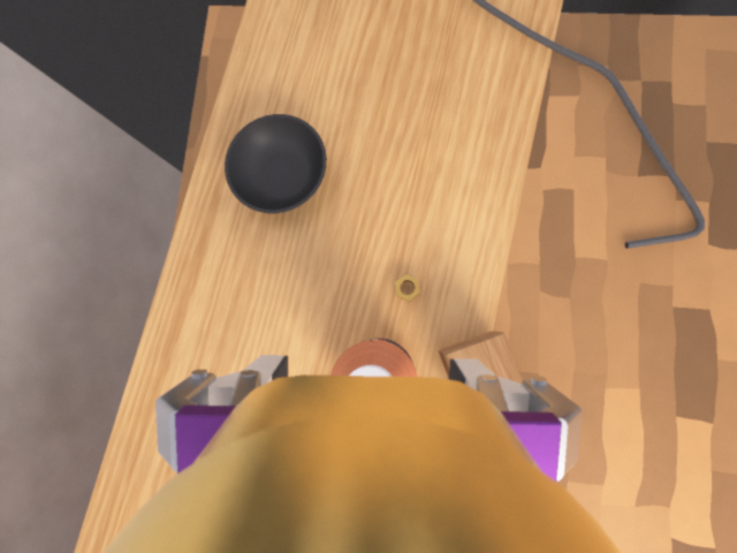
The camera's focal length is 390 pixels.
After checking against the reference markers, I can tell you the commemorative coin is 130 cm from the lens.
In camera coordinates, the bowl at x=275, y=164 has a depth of 35 cm.
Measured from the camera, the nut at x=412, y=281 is 32 cm away.
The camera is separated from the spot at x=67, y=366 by 63 cm.
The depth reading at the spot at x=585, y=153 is 33 cm.
